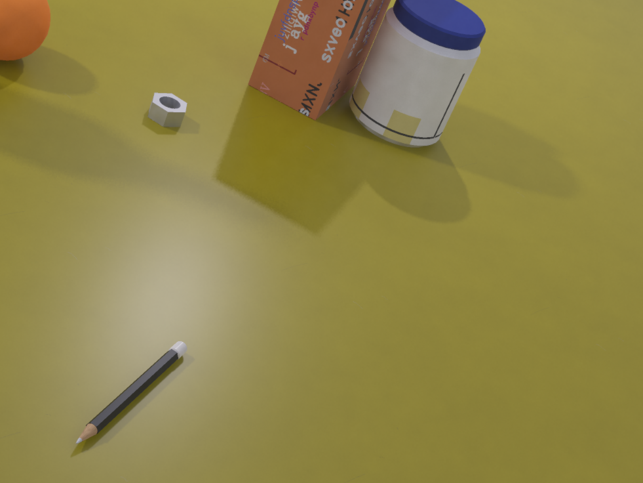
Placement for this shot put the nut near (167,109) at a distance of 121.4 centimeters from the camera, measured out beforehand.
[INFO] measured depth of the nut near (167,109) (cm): 121.4
